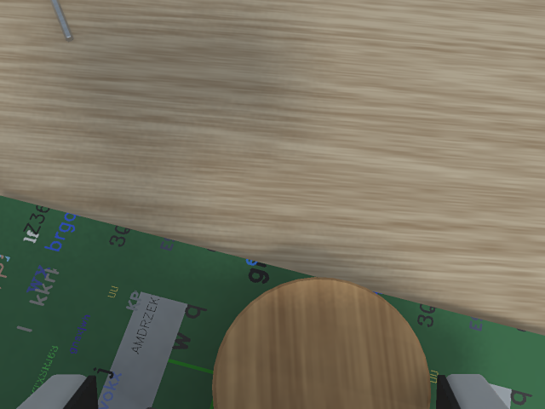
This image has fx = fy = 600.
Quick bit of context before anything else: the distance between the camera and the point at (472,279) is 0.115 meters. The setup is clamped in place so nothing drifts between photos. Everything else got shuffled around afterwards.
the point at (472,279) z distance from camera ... 0.115 meters.
